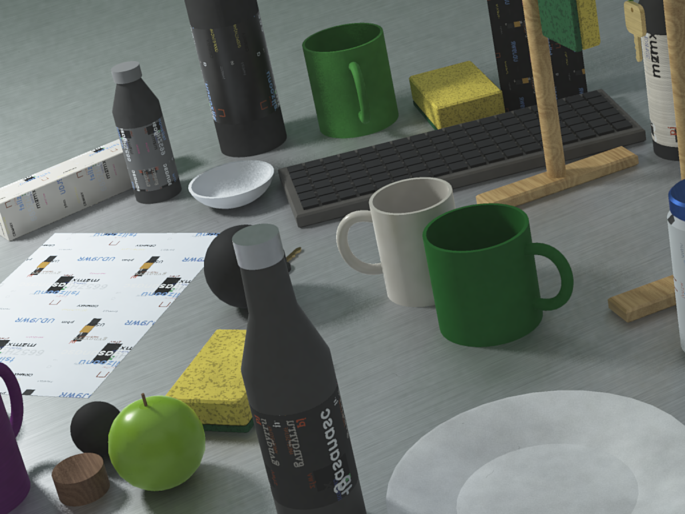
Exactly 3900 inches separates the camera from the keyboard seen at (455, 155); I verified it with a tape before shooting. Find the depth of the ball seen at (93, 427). approx. 46.9 inches
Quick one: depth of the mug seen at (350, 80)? approx. 65.9 inches
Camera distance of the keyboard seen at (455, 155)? I think there's been a mix-up: it looks like 61.6 inches, not 3900 inches.
